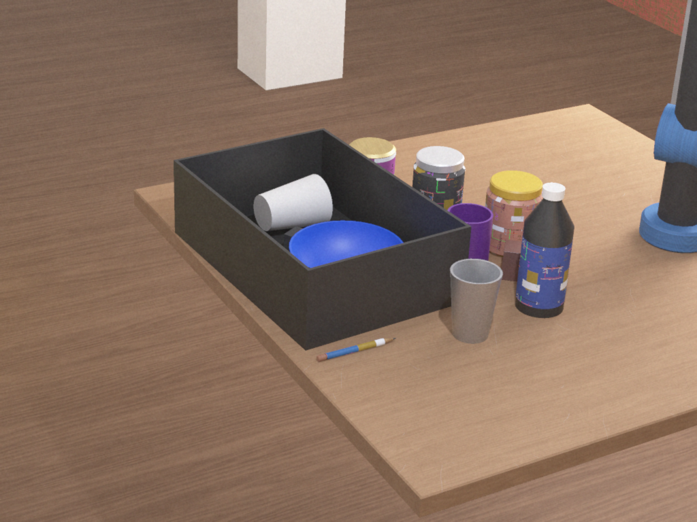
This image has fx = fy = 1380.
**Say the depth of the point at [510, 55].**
Close to 5.1m.

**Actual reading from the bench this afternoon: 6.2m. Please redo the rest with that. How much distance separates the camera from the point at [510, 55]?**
I'll go with the given 6.2m.

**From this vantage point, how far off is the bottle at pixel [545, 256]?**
The camera is 2.3m from the bottle at pixel [545, 256].

